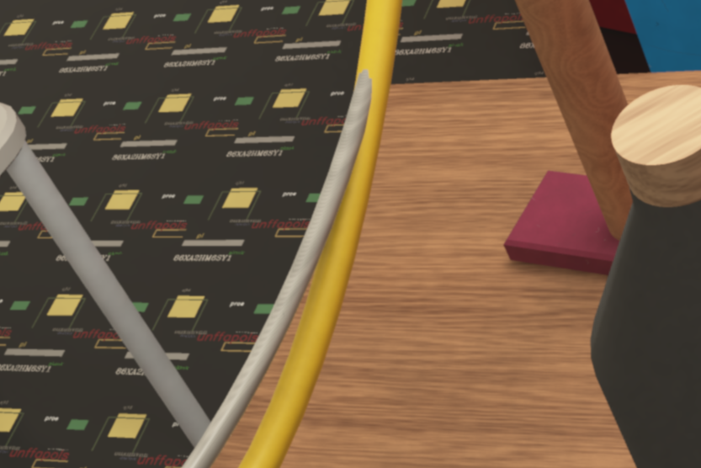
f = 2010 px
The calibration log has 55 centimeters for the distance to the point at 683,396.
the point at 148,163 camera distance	244.2 centimeters
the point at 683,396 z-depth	55 centimeters
